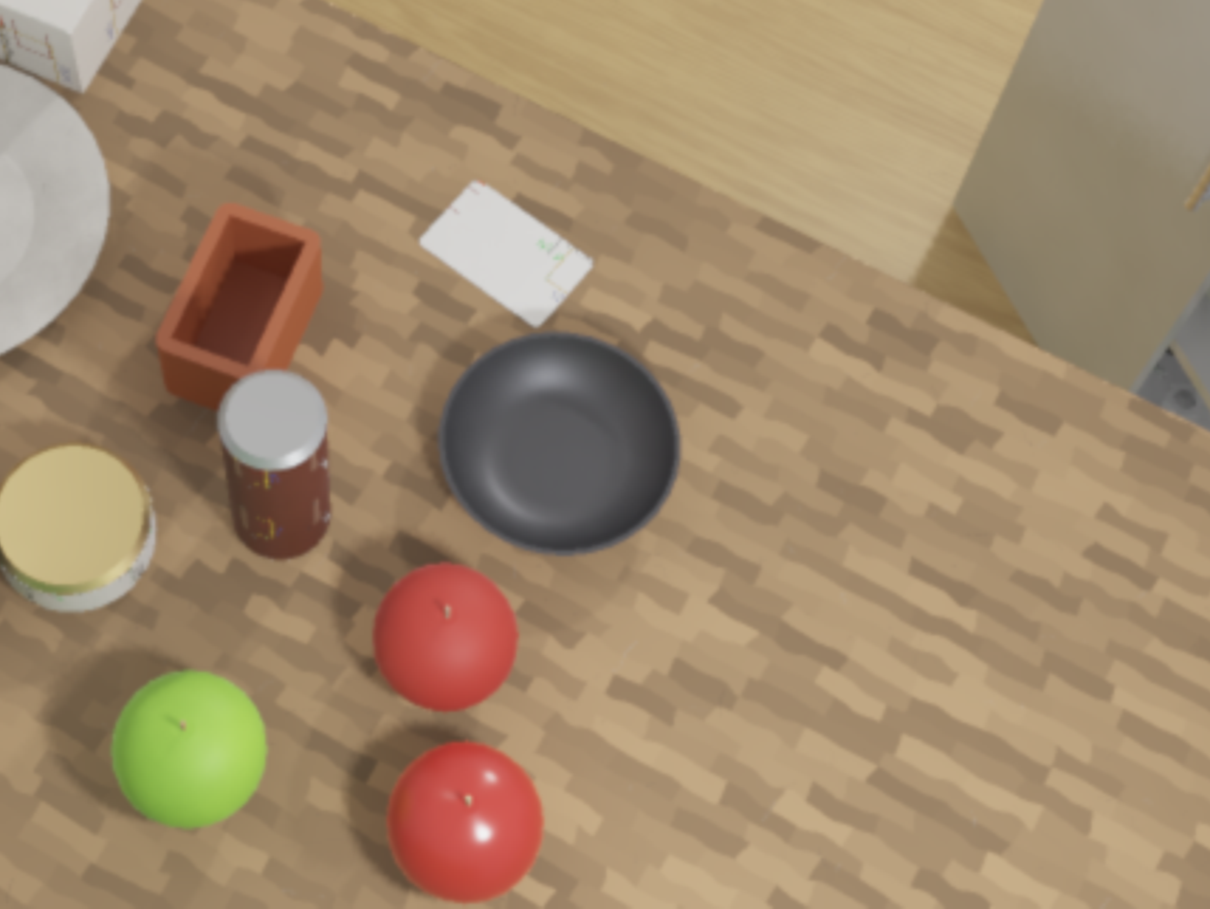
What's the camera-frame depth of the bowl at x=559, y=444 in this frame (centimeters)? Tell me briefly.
Roughly 127 cm.
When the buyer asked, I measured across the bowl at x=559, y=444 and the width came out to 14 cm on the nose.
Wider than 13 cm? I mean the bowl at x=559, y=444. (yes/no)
Yes
